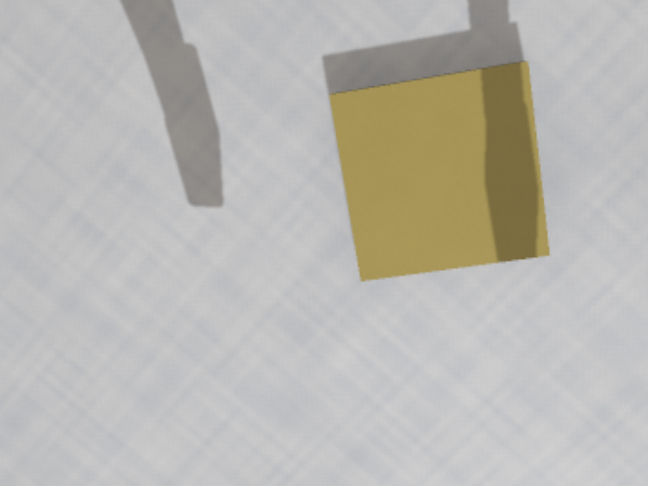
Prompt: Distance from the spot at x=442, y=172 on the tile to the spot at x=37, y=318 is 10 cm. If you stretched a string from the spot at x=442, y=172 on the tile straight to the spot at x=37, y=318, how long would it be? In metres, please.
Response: 0.1m.

